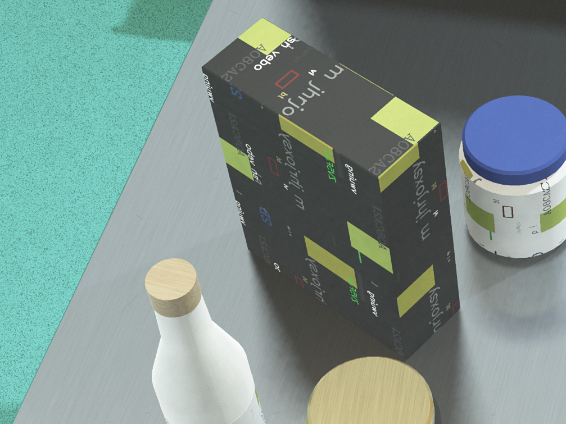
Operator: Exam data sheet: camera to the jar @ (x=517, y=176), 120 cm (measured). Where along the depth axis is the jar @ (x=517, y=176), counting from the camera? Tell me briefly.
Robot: The answer is 120 cm.
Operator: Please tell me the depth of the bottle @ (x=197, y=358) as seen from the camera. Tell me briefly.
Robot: Depth: 103.5 cm.
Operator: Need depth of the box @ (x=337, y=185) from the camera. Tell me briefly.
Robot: Depth: 112.4 cm.
